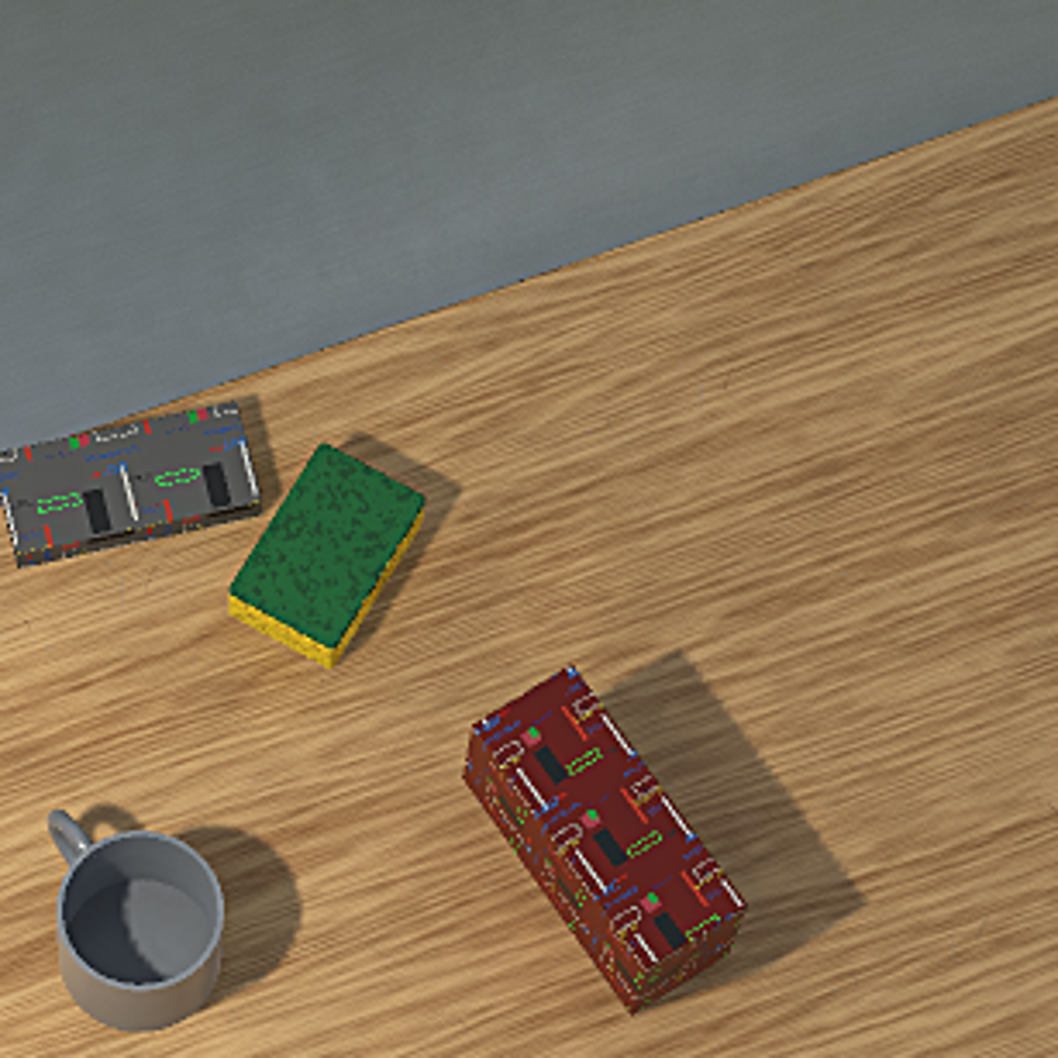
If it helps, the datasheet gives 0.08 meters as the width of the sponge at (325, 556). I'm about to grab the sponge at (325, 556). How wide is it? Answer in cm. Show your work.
True size = 8.0 cm (given)
Answer: 8.0 cm
